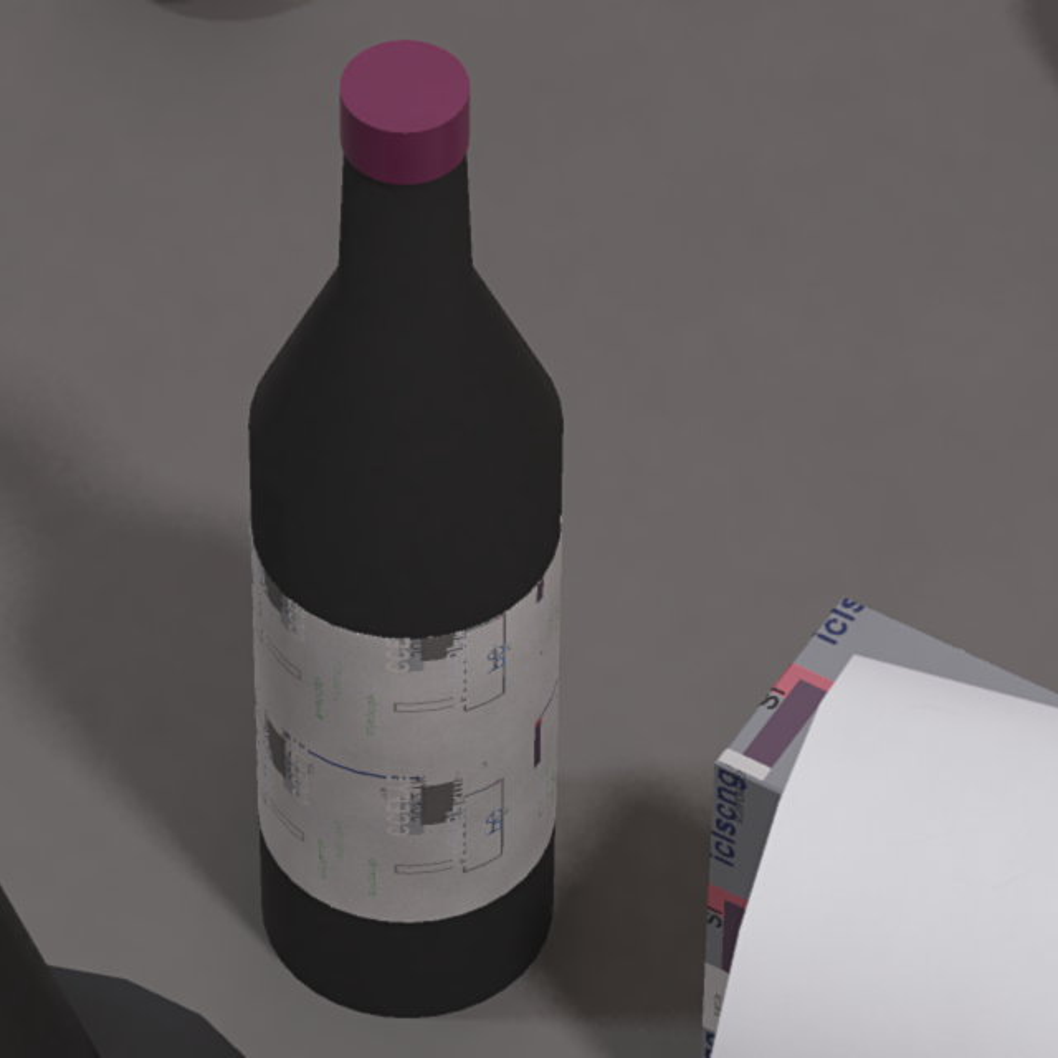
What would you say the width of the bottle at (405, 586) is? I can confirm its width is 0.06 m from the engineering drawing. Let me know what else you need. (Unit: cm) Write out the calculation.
Actual size = 6.0 cm (as stated)
So the width is 6.0 cm.
